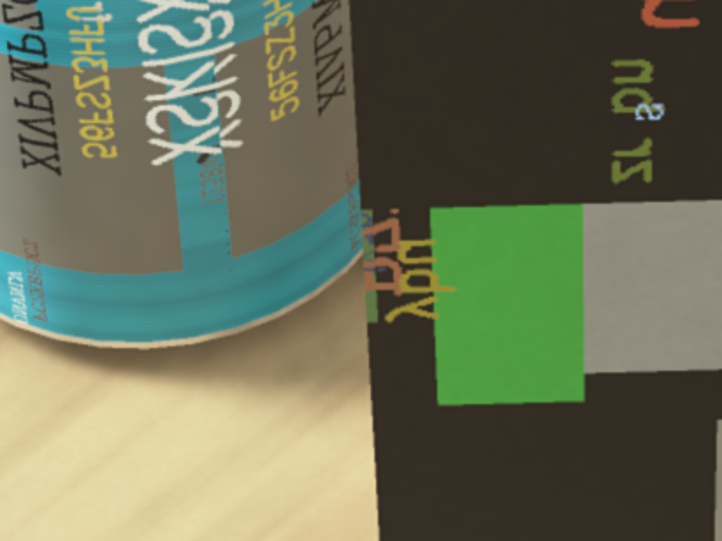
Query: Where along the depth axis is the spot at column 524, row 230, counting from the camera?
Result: It's about 0.32 meters away.
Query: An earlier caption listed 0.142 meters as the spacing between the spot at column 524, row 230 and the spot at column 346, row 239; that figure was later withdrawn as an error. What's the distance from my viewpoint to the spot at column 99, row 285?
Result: Its depth is about 0.514 meters.
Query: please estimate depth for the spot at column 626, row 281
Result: Around 0.323 meters.
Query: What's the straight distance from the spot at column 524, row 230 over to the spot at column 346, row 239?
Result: Roughly 0.204 meters.
